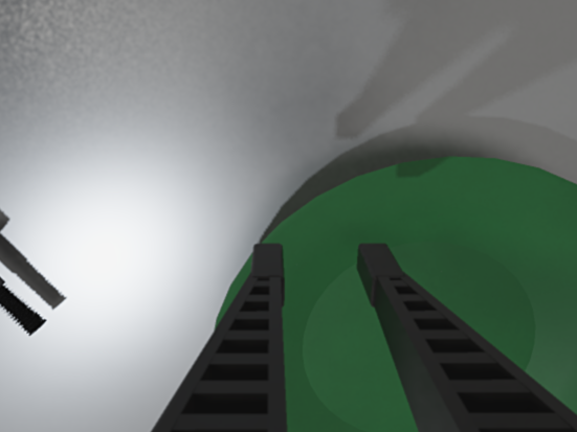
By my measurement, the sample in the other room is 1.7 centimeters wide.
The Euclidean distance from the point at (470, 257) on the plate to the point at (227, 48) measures 14 centimeters.
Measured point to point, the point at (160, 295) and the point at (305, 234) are 8 centimeters apart.
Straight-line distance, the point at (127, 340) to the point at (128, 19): 14 centimeters.
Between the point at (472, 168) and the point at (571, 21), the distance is 7 centimeters.
